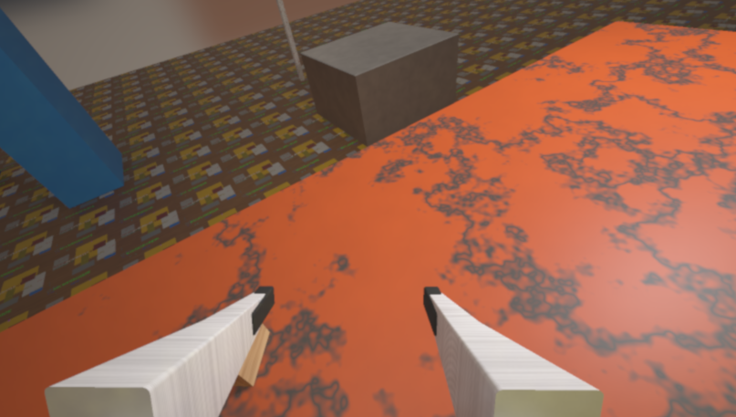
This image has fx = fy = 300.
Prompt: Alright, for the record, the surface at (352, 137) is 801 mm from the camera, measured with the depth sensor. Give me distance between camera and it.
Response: 801 mm

